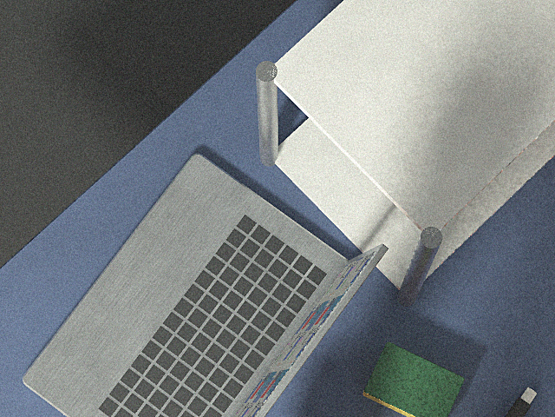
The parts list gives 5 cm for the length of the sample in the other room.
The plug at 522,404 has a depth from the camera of 191 cm.
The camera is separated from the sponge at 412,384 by 189 cm.
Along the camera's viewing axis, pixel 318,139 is 197 cm out.
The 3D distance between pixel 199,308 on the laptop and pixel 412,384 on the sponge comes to 24 cm.
